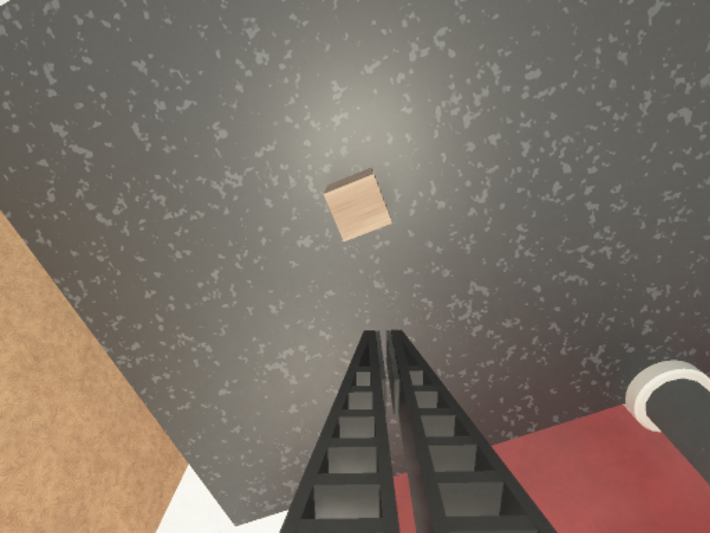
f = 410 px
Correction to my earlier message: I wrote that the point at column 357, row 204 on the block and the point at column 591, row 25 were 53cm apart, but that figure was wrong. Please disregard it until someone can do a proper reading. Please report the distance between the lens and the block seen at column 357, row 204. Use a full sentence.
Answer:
In camera coordinates, the block seen at column 357, row 204 has a depth of 37cm.
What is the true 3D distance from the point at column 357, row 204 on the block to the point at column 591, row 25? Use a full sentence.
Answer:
The segment joining the point at column 357, row 204 on the block and the point at column 591, row 25 has a length of 26cm.
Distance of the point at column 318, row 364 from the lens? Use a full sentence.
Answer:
Seen from the camera, the point at column 318, row 364 lies at a depth of 49cm.
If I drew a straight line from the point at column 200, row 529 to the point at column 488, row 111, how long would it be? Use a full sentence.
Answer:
The vector from the point at column 200, row 529 to the point at column 488, row 111 has a length of 204cm.
